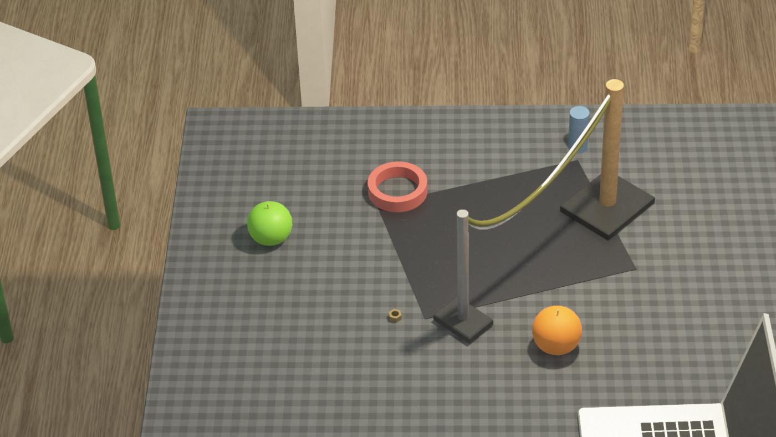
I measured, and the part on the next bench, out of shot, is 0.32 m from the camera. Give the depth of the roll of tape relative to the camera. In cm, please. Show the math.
Actual span ≈ 10.1 cm
Edges: (368, 186), (427, 186)
Span in pixels = 427 − 368 = 59 px
Focal length ≈ 2060 px
Distance from the camera = focal length × actual span / span in pixels = 2060 × 10.1 / 59 = 352.6 cm
